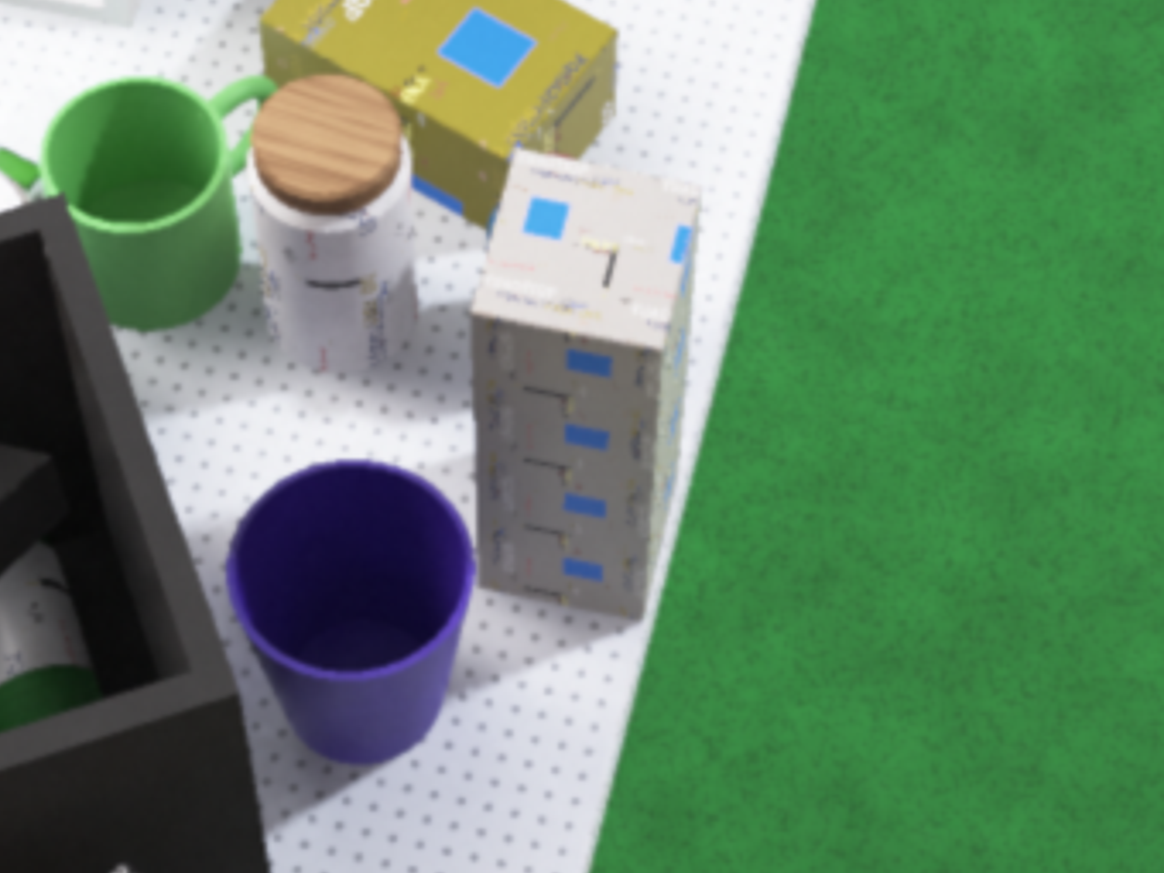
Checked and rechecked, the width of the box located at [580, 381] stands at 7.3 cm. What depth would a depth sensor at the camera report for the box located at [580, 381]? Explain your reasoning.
Real size = 7.3 cm (from the question)
Endpoints: (475, 377), (683, 394)
Apparent size = √((683 - 475)² + (394 - 377)²) = 209 px
Focal length ≈ 3350 px
Distance from the camera = focal length · real size / apparent size = 3350 · 7.3 / 209 = 117.0 cm
